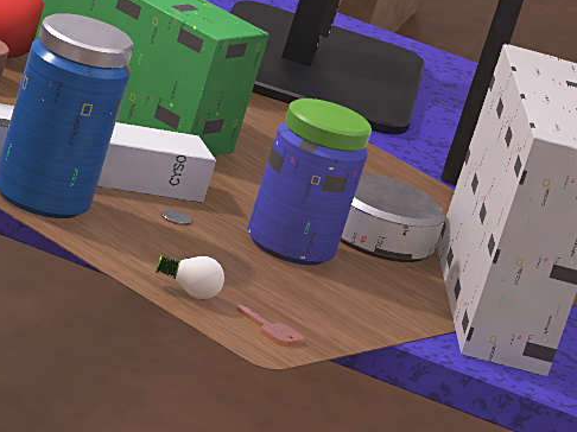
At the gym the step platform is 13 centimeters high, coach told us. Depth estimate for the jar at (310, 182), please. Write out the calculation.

Physical size ~ 11.7 cm
Endpoints: (285, 260), (334, 103)
Size in the image = sqrt((334 - 285)**2 + (260 - 103)**2) = 164 px
Focal length ~ 3420 px
Depth = focal length * physical size / size in the image = 3420 * 11.7 / 164 = 244.0 cm
